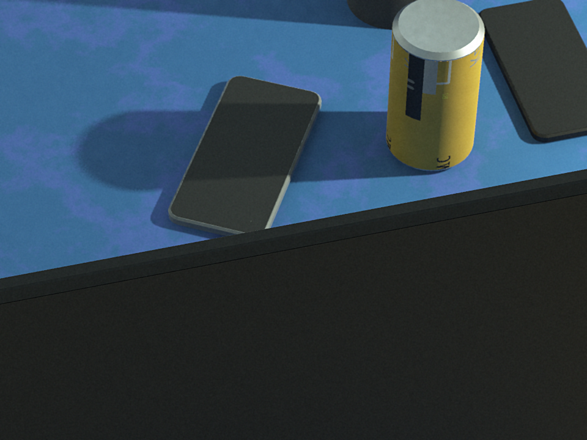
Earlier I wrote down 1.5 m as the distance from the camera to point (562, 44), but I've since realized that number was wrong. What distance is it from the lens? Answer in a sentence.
Measured from the camera, point (562, 44) is 1.68 m away.
